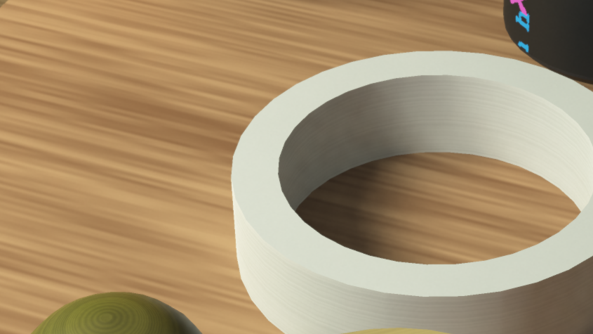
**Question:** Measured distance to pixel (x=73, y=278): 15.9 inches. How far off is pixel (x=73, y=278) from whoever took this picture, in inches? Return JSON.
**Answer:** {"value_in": 15.9}

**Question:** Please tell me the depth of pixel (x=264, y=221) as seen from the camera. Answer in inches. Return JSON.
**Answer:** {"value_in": 15.1}

